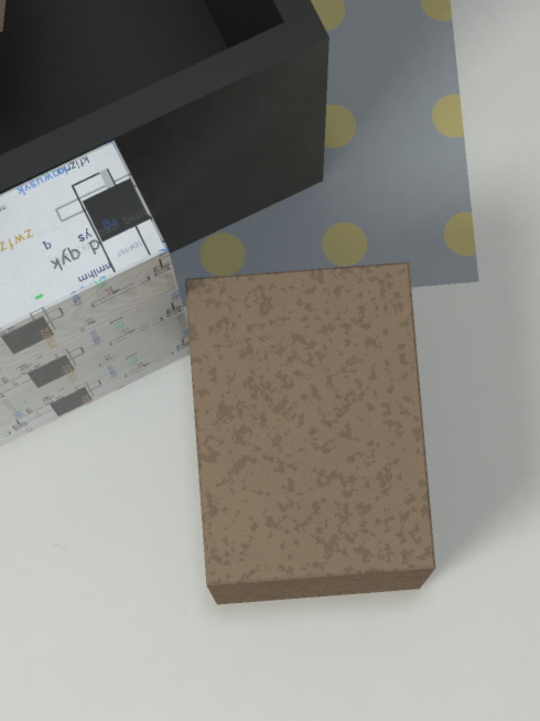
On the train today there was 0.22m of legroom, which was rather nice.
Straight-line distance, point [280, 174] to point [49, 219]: 0.16m.
